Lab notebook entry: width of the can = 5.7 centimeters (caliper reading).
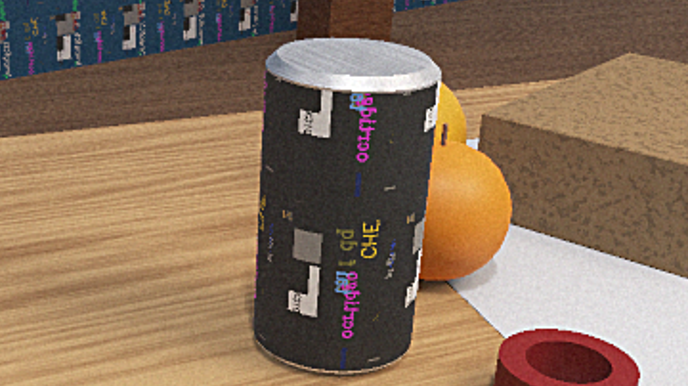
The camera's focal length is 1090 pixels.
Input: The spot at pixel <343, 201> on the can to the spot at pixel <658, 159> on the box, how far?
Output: 18.3 centimeters.
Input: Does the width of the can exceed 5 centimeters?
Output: Yes.
